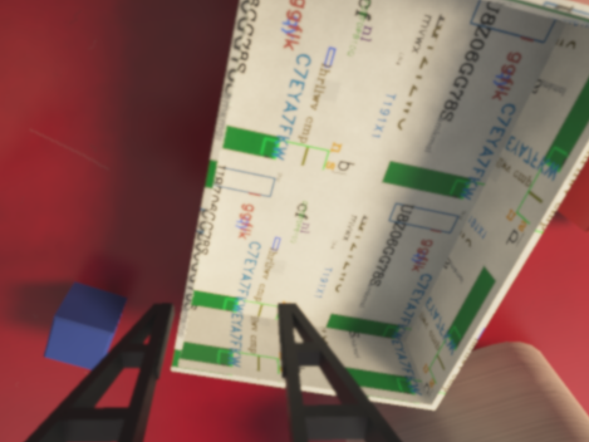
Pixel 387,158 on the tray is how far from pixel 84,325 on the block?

13 centimetres.

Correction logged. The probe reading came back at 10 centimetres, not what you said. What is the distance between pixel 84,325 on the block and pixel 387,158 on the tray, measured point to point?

10 centimetres.

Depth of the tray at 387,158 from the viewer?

12 centimetres.

